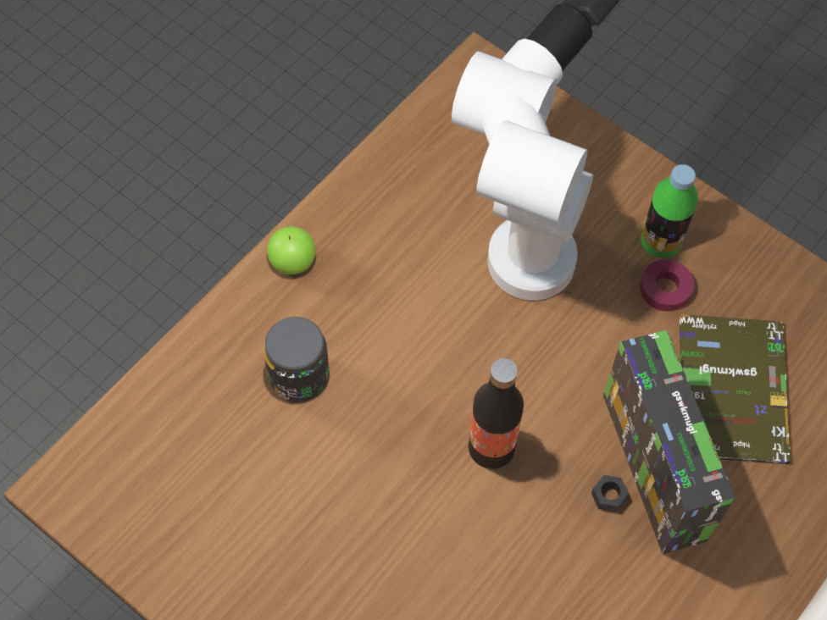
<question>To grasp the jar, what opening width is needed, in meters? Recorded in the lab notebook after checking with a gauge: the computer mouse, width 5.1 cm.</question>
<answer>That'd be about 0.08 m.</answer>
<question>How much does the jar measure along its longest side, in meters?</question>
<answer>Looks like 0.11 m.</answer>
